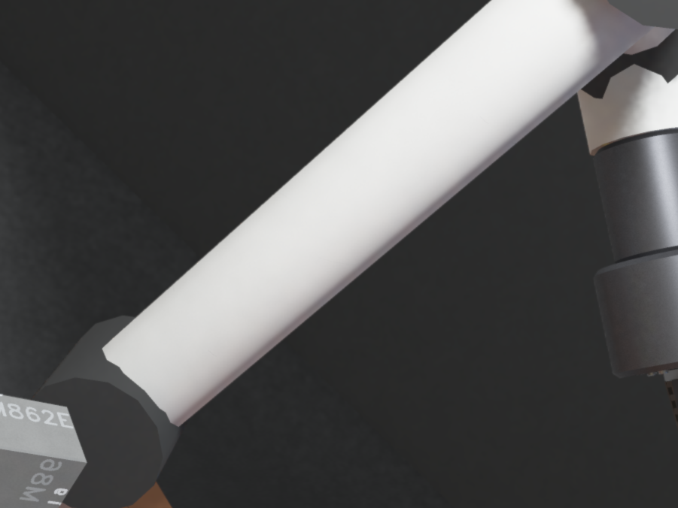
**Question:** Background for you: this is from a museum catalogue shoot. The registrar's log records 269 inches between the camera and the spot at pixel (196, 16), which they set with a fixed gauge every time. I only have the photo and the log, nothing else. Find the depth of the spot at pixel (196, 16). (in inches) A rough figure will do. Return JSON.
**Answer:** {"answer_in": 269}

